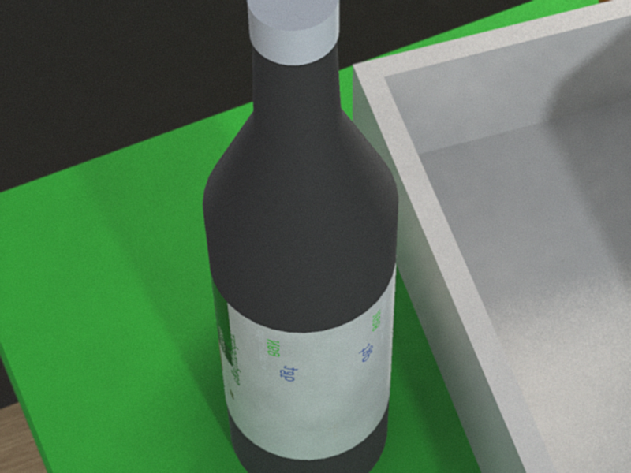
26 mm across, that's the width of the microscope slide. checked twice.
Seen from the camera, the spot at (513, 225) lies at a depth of 838 mm.
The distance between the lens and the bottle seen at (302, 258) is 596 mm.
